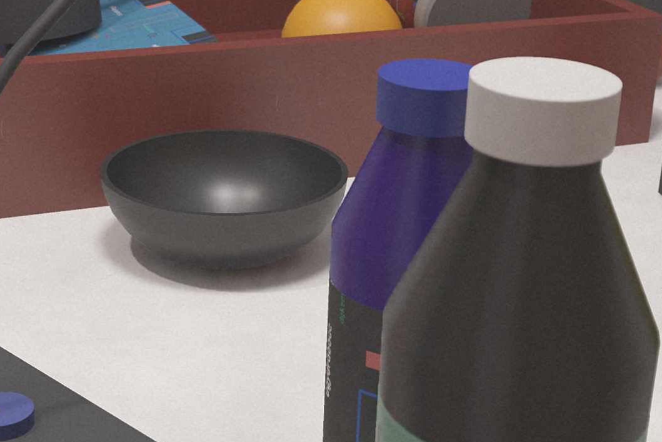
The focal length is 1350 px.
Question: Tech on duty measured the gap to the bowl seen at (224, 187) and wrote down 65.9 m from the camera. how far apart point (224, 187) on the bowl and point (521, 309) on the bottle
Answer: 40.7 centimetres

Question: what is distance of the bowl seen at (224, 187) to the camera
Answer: 65.9 m can't be right. It looks like about 65.9 centimetres.

